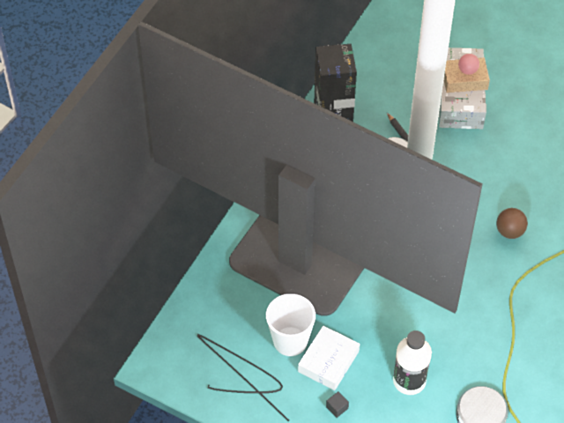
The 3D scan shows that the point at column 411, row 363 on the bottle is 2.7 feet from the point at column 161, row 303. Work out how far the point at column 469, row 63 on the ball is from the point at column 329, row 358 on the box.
~2.1 feet.

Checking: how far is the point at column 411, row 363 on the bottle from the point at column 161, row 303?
2.7 feet.

